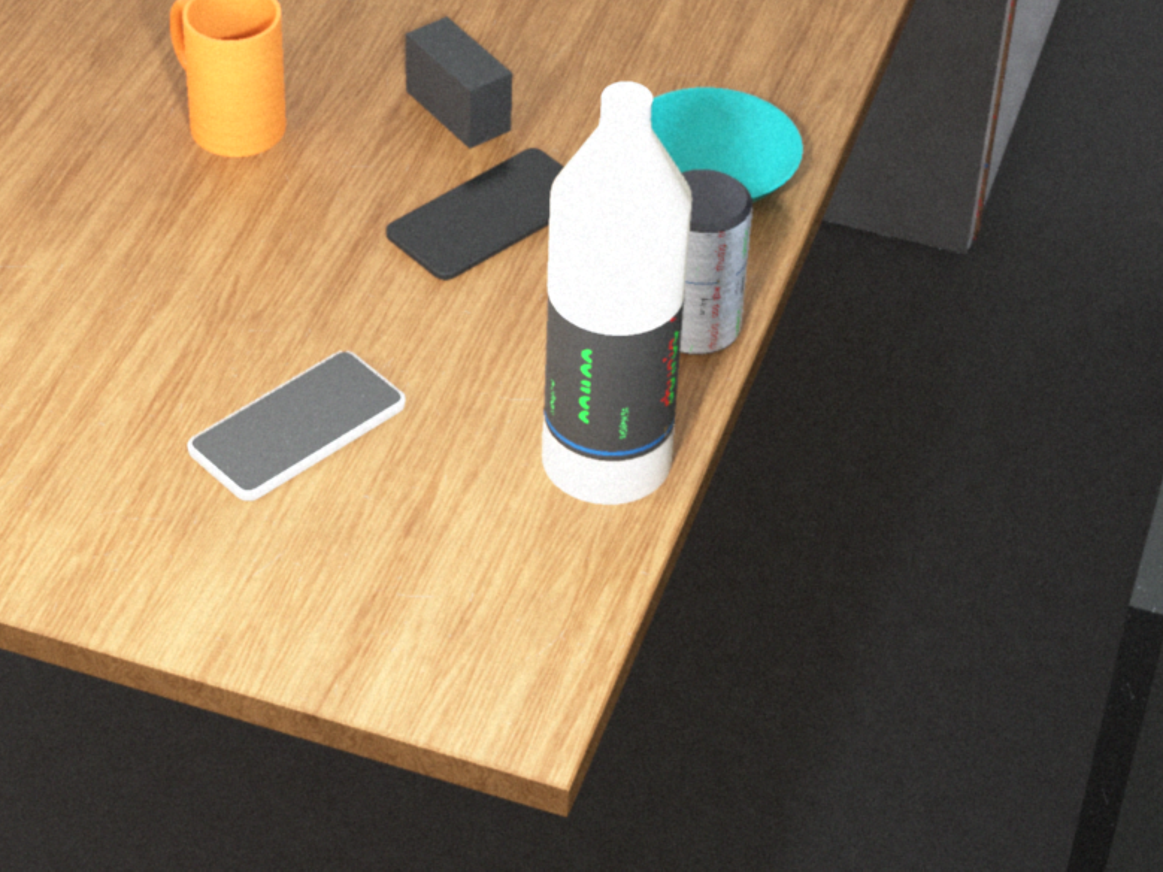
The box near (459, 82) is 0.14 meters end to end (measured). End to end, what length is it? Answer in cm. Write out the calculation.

Actual size ~ 14.0 cm (given)
No estimate is needed, so the answer is 14.0 cm.
